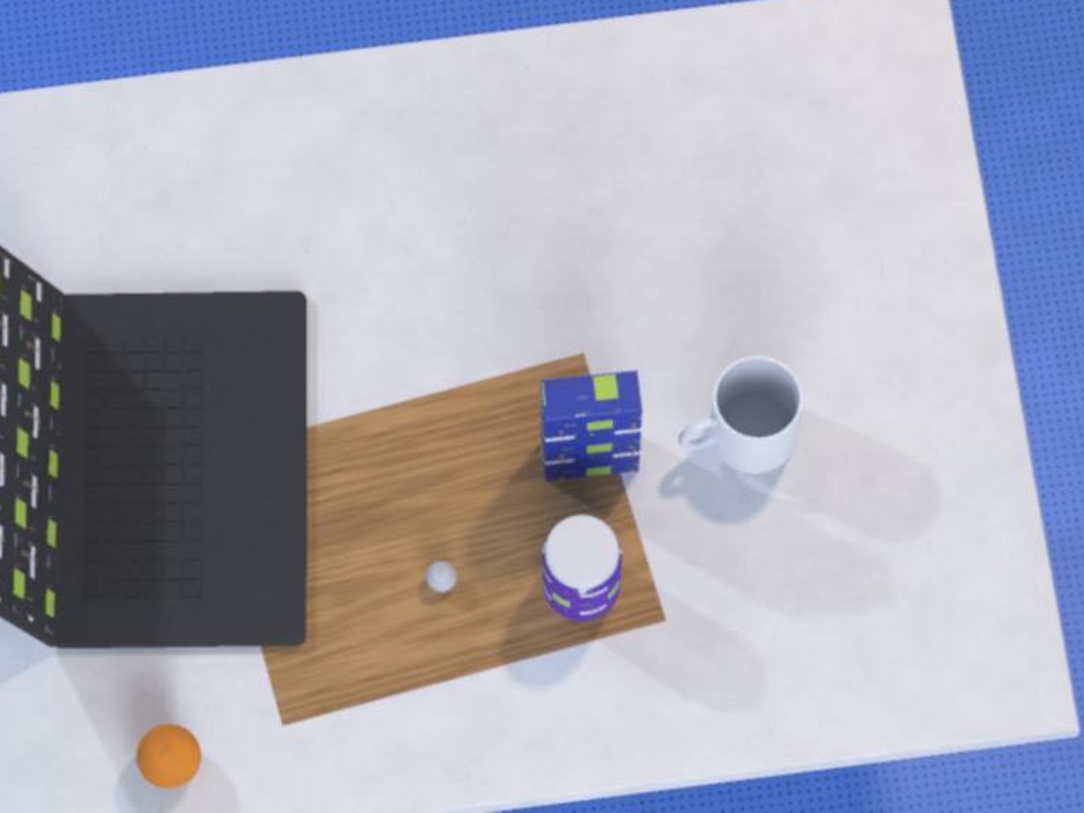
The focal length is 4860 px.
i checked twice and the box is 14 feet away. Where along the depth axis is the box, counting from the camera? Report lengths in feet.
14
